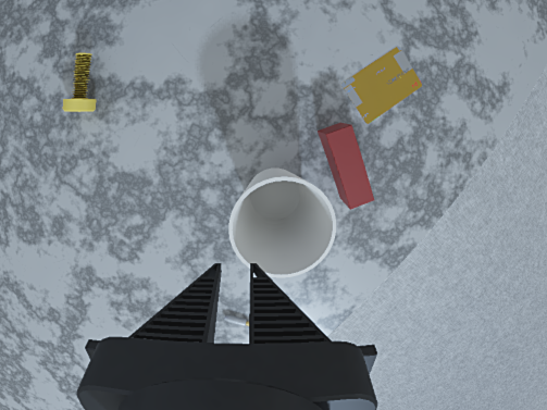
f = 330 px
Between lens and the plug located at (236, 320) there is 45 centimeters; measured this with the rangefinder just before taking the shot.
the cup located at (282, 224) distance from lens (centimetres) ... 40
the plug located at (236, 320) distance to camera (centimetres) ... 45
